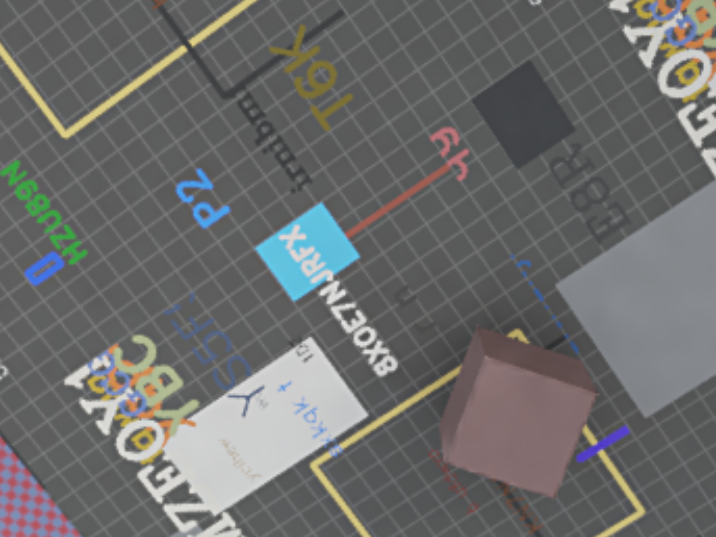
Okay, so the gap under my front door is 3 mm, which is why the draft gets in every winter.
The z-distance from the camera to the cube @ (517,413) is 439 mm.
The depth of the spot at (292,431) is 482 mm.
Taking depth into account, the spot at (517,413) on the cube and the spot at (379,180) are 91 mm apart.
